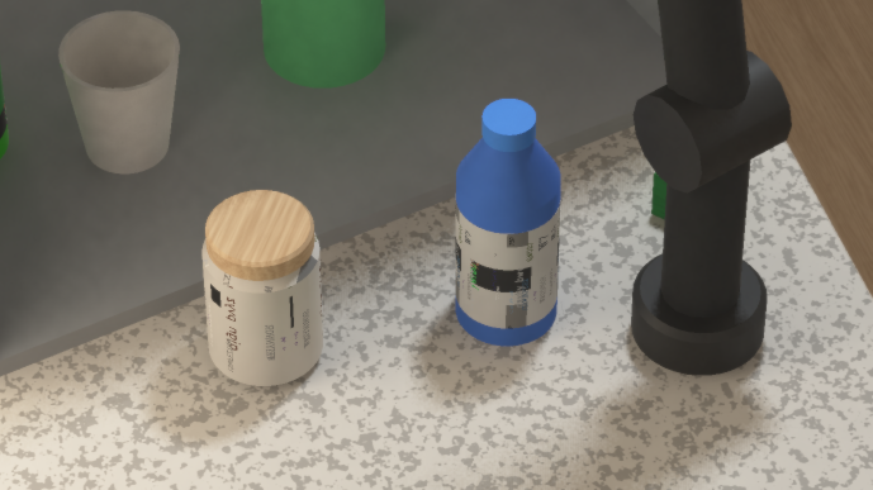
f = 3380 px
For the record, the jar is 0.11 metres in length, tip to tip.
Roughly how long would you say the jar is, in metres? No need to estimate: it's 0.11 meters.
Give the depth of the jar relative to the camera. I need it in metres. It's 1.82 meters away.
